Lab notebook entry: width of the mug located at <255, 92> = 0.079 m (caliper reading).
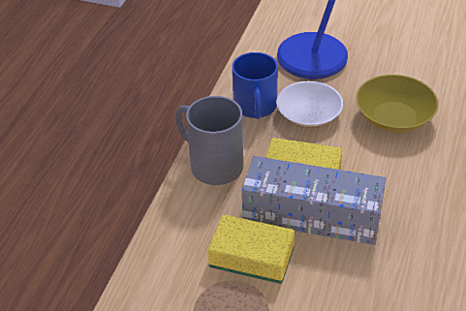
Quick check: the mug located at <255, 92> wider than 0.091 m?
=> no
